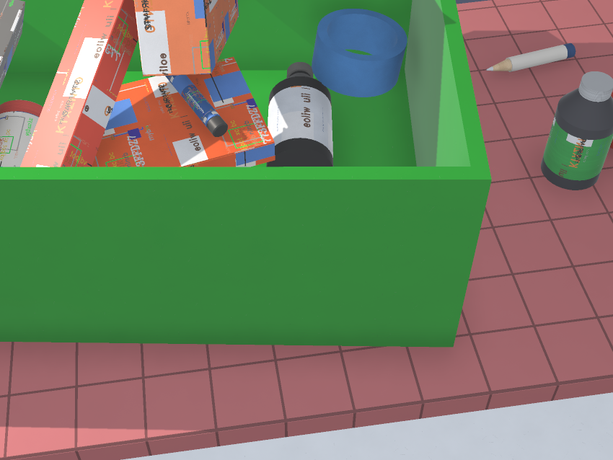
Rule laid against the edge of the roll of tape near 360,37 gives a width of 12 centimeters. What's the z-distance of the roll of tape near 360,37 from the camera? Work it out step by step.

Real size = 12.0 cm, as given
Edges: (315, 43), (402, 62)
Size in pixels = √((402 - 315)² + (62 - 43)²) = 89 px
Focal length ≈ 880 px
Distance = focal length · real size / size in pixels = 880 · 12.0 / 89 = 118.7 cm
